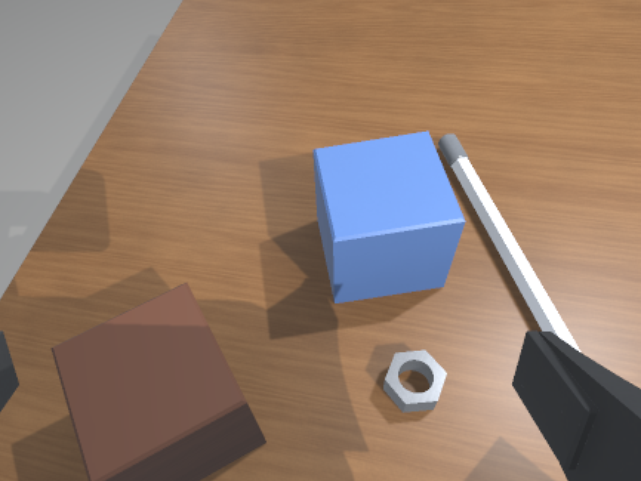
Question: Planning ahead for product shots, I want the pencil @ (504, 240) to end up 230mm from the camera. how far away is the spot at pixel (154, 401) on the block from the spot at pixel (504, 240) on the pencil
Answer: approx 127mm

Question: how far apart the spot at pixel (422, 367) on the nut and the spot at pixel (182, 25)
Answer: Roughly 230mm in a straight line.

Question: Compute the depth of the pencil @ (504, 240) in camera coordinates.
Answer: About 180mm from the camera.

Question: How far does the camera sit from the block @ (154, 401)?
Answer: Roughly 117mm.

